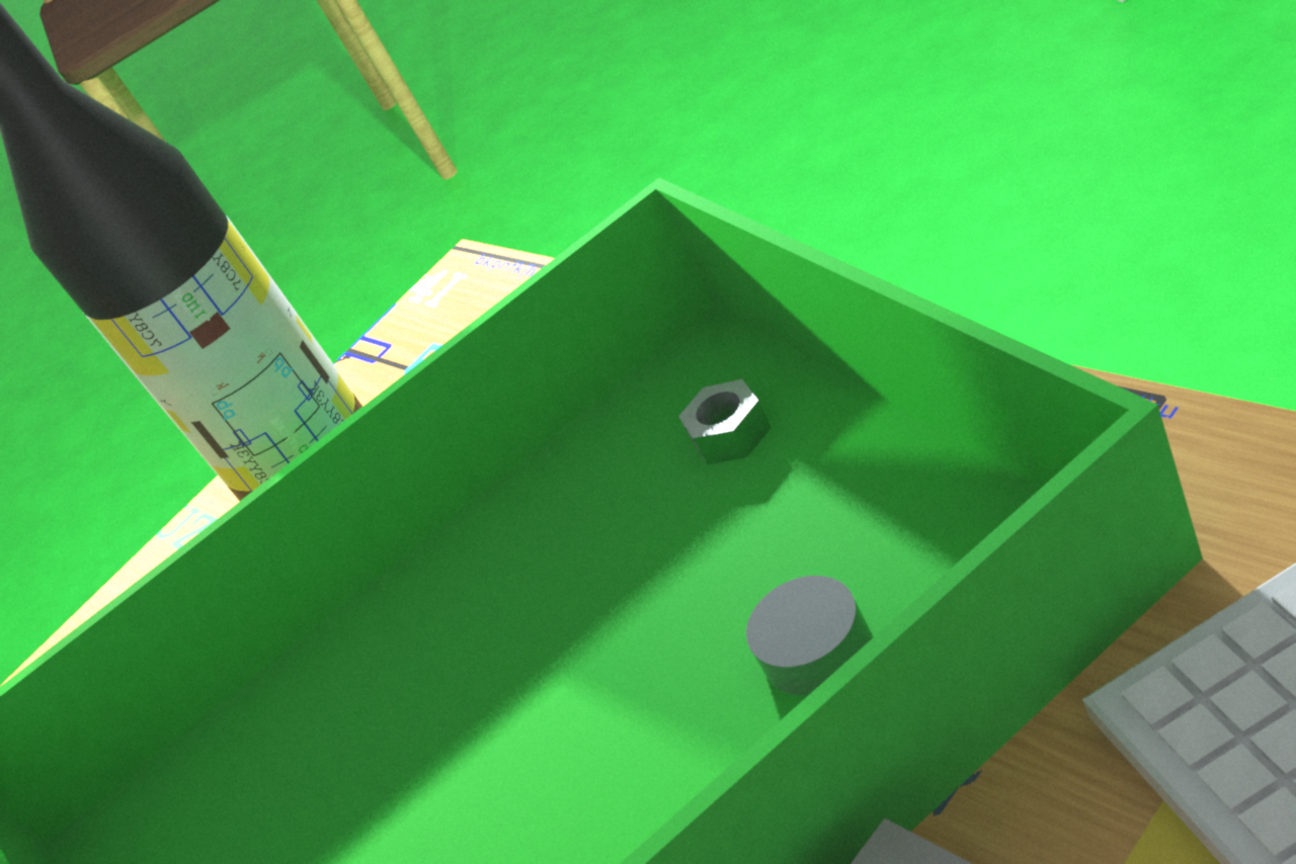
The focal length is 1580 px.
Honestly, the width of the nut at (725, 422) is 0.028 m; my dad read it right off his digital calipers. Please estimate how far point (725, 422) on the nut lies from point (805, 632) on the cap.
Straight line: 0.116 m.
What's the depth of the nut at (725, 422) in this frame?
The camera is 0.589 m from the nut at (725, 422).
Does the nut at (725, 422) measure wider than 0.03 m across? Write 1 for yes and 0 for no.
0
